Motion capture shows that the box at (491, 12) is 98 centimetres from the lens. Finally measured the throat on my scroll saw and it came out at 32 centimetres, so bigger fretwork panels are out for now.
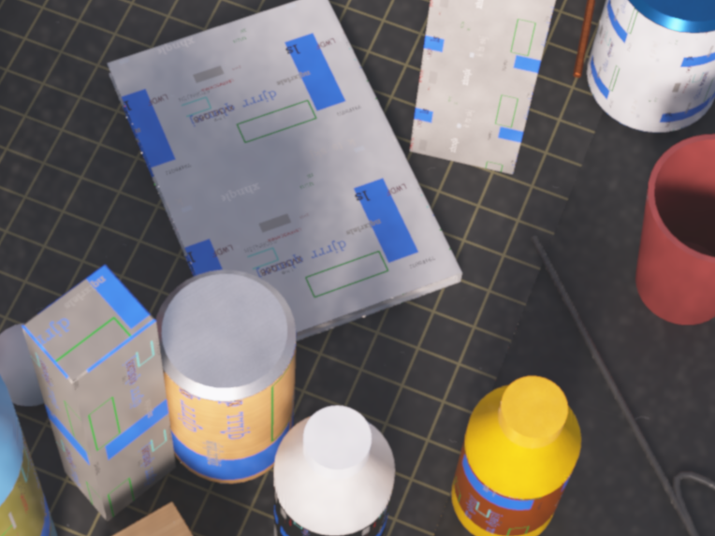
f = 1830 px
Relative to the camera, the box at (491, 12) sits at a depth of 98 centimetres.
